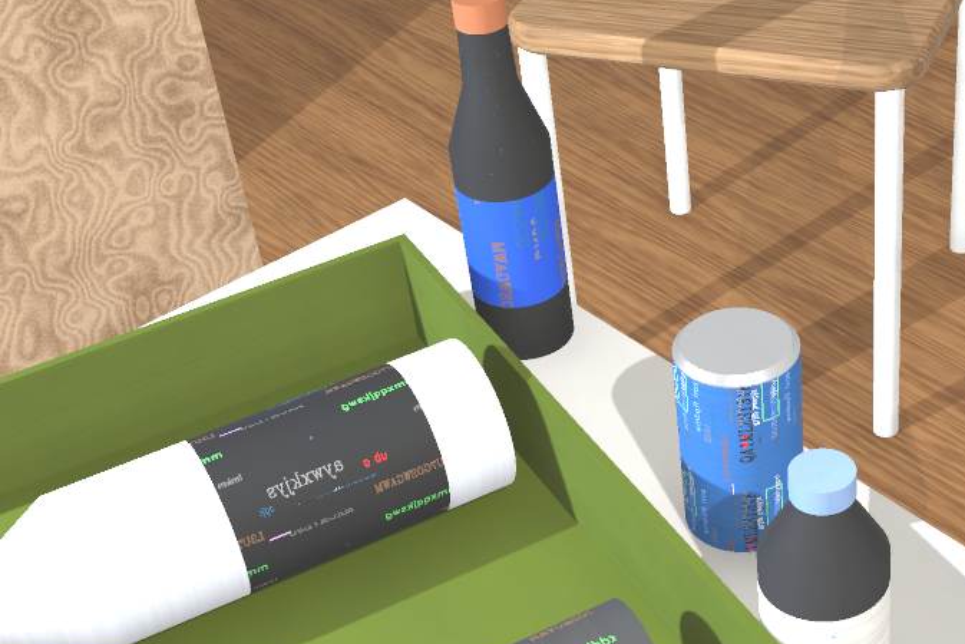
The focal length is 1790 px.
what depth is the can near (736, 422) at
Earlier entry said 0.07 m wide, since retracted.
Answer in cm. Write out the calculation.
Actual size ~ 6.4 cm
Edge pixels: (678, 435), (801, 425)
Size in the image = sqrt((801 - 678)**2 + (435 - 425)**2) = 123 px
Distance = focal length * actual size / size in the image = 1790 * 6.4 / 123 = 93.1 cm
